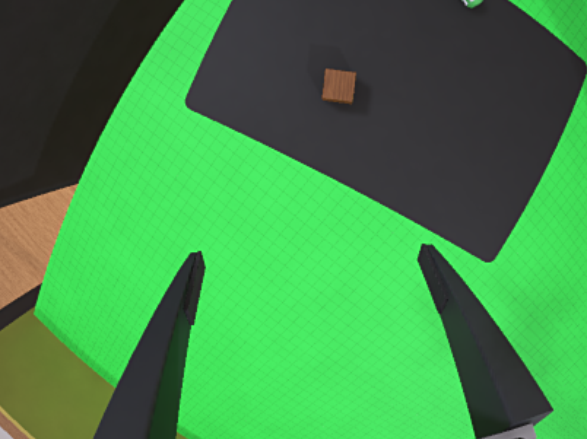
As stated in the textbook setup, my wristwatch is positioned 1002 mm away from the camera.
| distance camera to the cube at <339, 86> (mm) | 325 |
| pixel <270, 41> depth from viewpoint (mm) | 348 |
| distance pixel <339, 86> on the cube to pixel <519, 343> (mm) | 426 |
